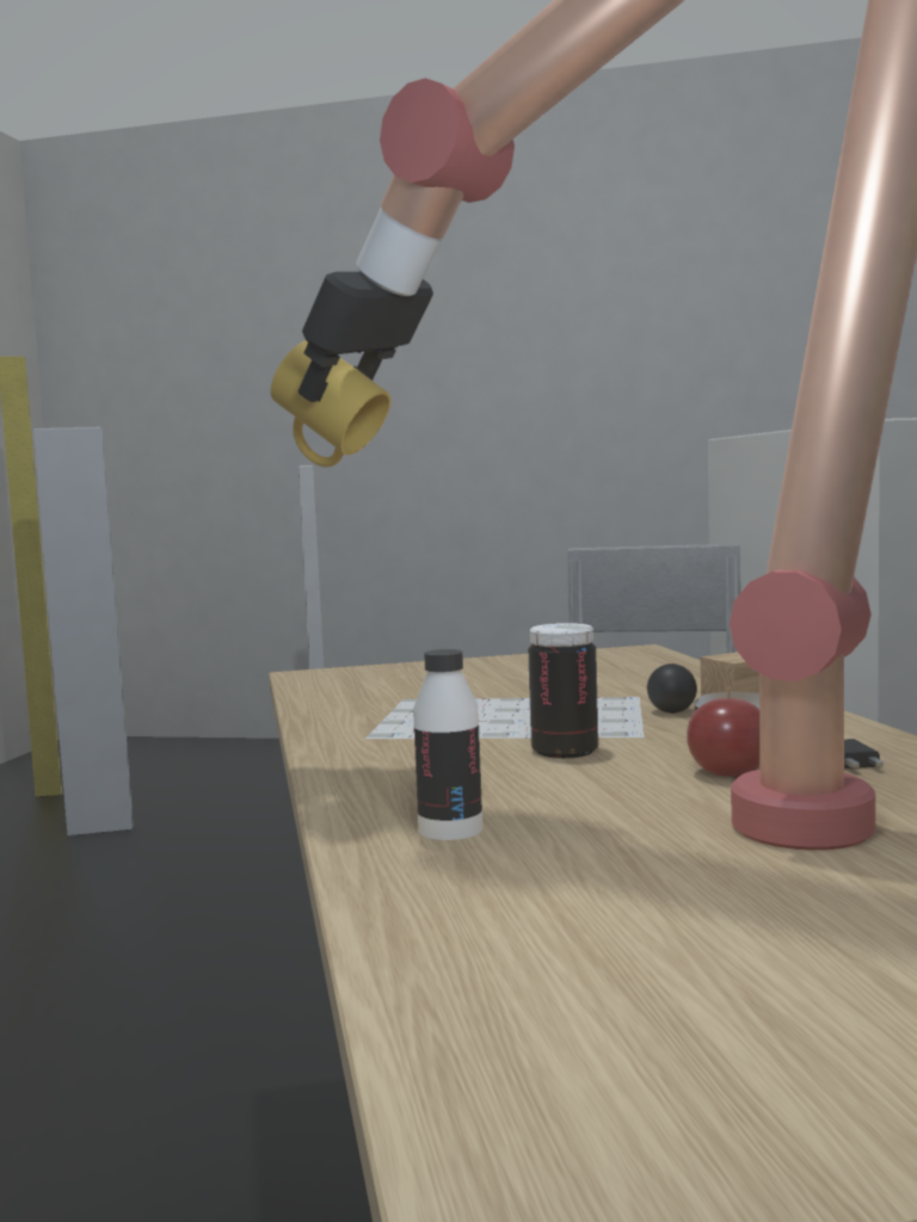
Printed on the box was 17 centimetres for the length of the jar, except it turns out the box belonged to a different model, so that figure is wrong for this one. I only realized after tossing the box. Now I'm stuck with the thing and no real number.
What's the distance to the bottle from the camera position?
80.3 centimetres.
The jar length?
12.9 centimetres.
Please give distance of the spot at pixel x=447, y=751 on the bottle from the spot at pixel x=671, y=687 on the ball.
45.9 centimetres.
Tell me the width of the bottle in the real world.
4.9 centimetres.
